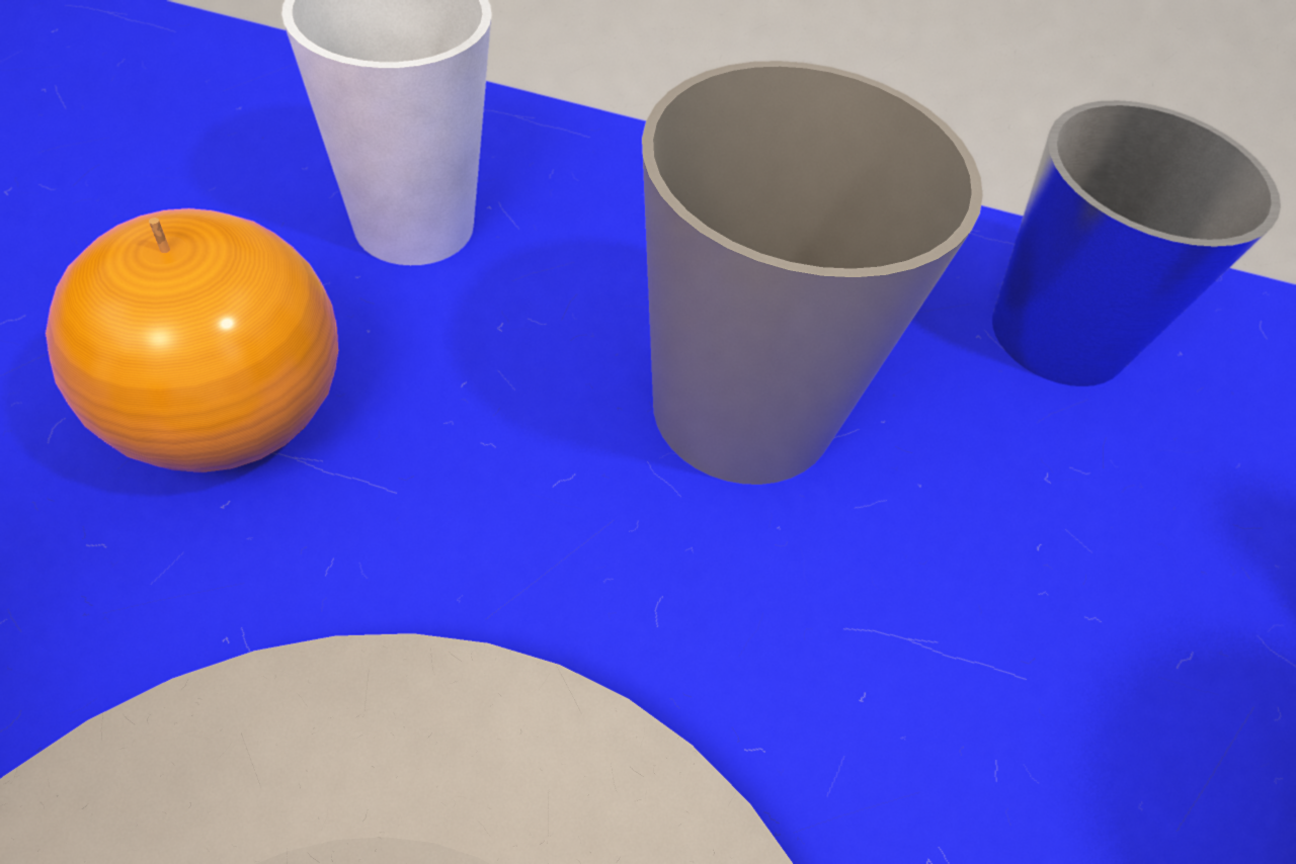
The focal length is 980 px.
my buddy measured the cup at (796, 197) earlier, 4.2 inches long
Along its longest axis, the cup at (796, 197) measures 4.2 inches.
